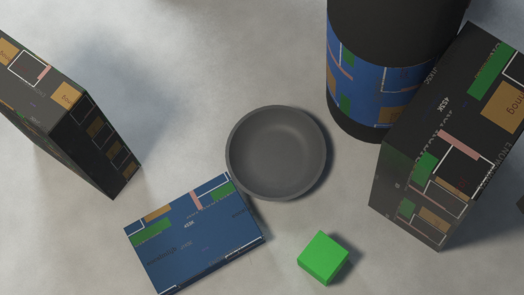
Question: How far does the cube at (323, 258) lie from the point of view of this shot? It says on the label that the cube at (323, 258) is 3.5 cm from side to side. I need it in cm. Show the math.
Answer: True size = 3.5 cm (from the question)
Edge pixels: (307, 245), (338, 270)
Apparent size = √((338 − 307)² + (270 − 245)²) = 40 px
Focal length ≈ 830 px
Distance = focal length × true size / apparent size = 830 × 3.5 / 40 = 72.6 cm
